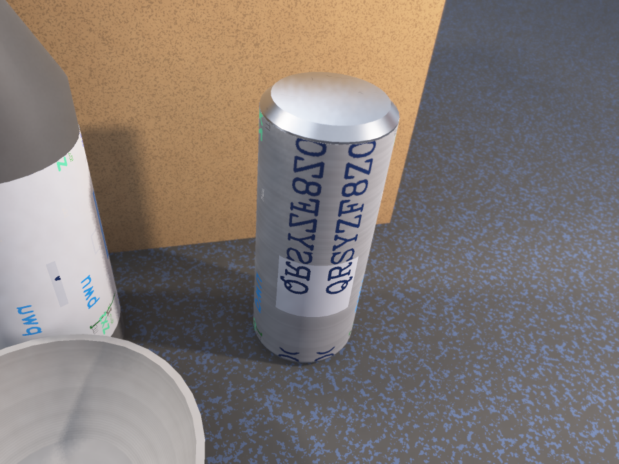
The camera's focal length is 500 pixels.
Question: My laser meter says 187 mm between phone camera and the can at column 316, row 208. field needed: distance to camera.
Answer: 187 mm

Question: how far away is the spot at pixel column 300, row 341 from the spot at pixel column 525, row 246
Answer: 189 mm

